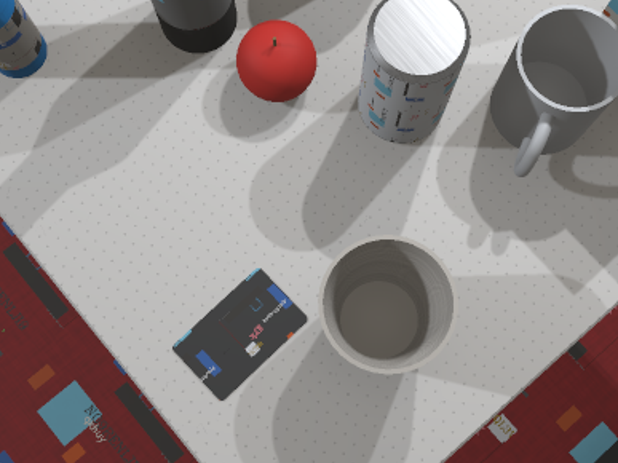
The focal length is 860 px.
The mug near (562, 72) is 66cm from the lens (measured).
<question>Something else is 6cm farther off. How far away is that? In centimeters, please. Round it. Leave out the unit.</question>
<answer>72</answer>
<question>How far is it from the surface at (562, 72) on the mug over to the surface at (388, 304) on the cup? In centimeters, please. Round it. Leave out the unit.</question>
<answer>23</answer>
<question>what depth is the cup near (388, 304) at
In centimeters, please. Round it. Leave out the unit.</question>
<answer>62</answer>
